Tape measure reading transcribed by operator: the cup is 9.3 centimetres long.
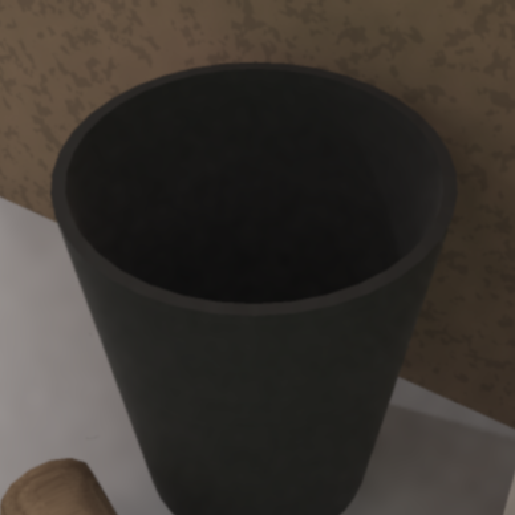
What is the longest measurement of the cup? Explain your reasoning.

Actual size: about 9.3 cm (given)
So the length is 9.3 cm.
